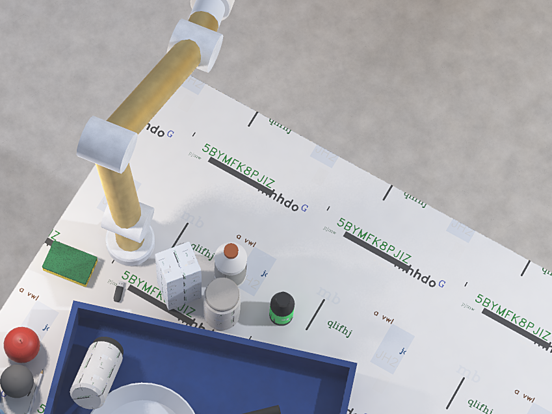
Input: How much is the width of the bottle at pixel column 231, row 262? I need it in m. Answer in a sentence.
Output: For the bottle at pixel column 231, row 262, the width is 0.06 metres.
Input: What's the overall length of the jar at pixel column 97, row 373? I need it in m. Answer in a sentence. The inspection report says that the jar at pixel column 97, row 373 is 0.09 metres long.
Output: The span of the jar at pixel column 97, row 373 along its longest direction is 0.09 metres.
